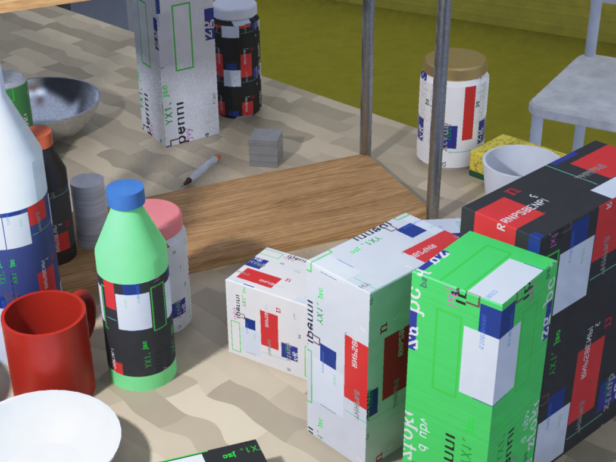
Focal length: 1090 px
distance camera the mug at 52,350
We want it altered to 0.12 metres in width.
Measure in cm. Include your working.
Physical size ≈ 6.8 cm
Edge pixels: (5, 342), (90, 342)
Size in pixels = 90 - 5 = 85 px
Distance = focal length * physical size / size in pixels = 1090 * 6.8 / 85 = 87.2 cm
